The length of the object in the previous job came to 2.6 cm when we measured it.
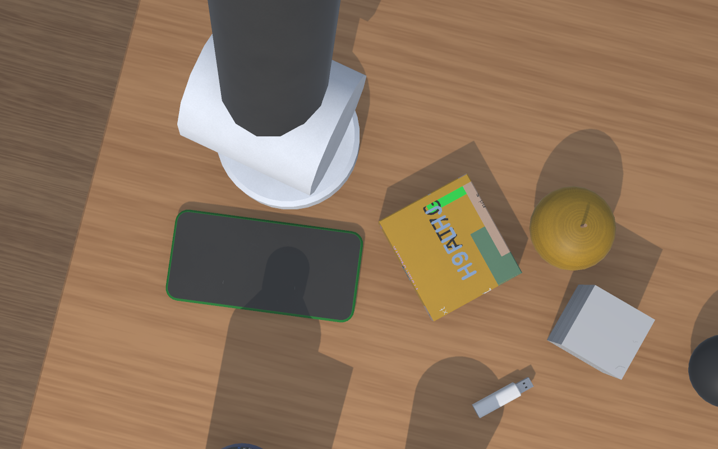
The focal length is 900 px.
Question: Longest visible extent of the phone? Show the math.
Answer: Distance ≈ 71.7 cm
Edge pixels: (170, 253), (358, 278)
Size in pixels = √((358 - 170)² + (278 - 253)²) = 190 px
Physical size = distance × size in pixels / focal length = 71.7 × 190 / 900 = 15.1 cm
